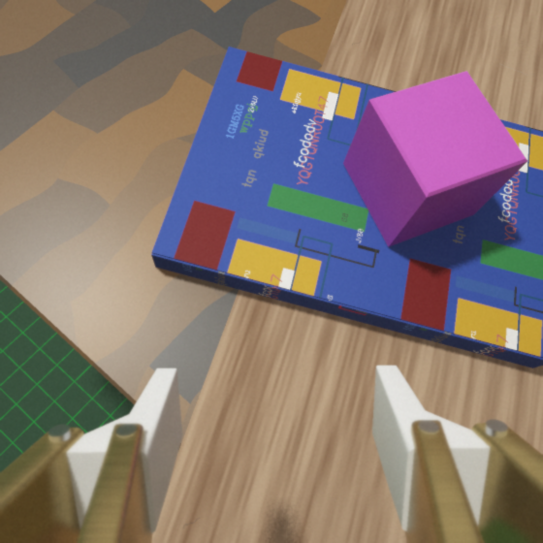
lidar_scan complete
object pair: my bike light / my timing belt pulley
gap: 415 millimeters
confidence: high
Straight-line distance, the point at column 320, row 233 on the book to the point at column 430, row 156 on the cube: 74 millimeters.
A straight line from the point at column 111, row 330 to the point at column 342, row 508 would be 151 millimeters long.
